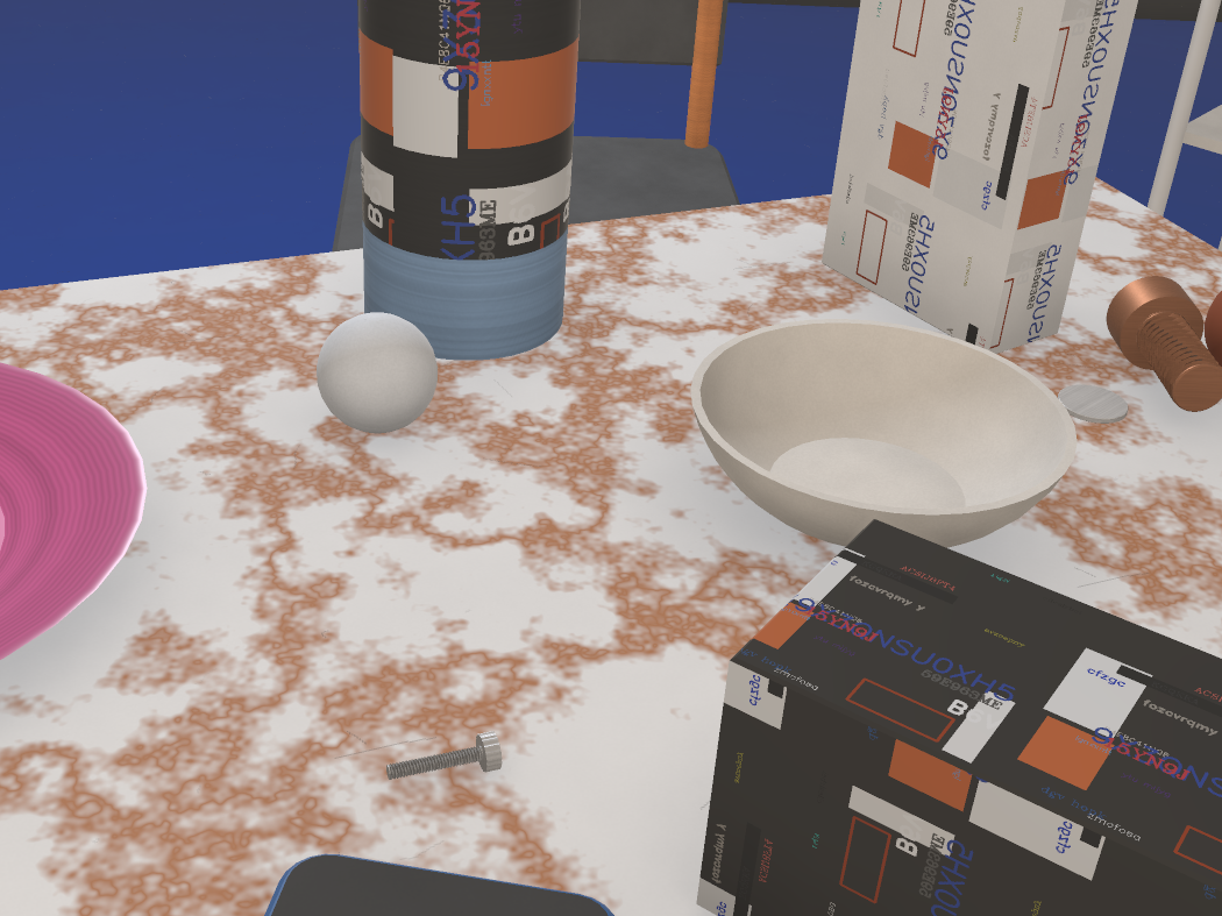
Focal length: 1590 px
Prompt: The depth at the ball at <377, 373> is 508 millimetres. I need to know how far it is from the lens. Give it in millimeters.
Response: 508 millimetres

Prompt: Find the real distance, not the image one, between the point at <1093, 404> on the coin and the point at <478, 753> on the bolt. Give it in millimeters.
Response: 290 millimetres

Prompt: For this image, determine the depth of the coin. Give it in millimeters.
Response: 575 millimetres

